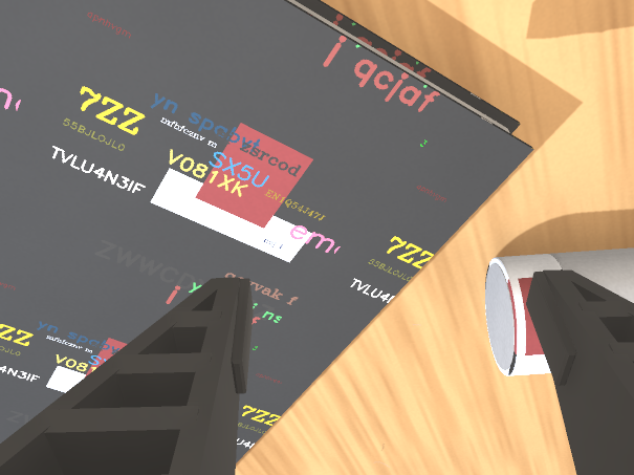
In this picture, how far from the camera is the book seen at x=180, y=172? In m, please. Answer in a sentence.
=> It's 0.122 metres away.
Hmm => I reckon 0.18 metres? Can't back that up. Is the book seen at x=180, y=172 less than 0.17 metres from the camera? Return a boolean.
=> True
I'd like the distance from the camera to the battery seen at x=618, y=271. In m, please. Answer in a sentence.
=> I'd say 0.135 metres.
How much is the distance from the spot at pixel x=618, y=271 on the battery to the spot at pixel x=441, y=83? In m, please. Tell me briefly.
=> 0.054 metres or so.
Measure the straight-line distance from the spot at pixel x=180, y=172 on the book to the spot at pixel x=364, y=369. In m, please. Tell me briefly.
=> Around 0.081 metres.
